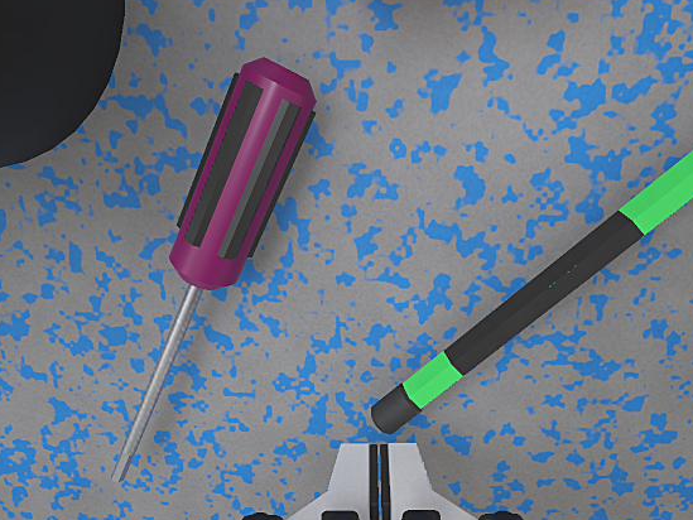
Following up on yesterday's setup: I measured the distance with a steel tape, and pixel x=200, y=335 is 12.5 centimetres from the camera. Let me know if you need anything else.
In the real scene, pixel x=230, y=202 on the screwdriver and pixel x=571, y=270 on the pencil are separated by 7.3 centimetres, point to point.
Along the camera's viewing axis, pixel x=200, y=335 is 12.5 centimetres out.
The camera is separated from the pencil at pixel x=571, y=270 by 10.5 centimetres.
